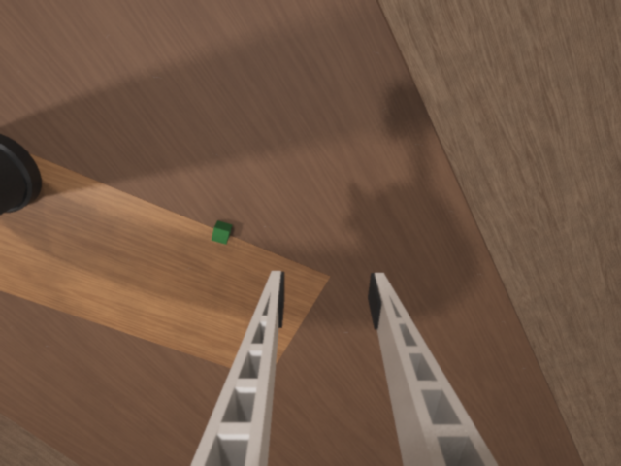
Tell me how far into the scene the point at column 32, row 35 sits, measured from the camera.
approx. 365 mm
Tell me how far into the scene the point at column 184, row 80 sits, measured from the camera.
approx. 382 mm
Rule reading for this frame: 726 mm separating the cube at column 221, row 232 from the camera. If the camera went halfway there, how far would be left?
363 mm
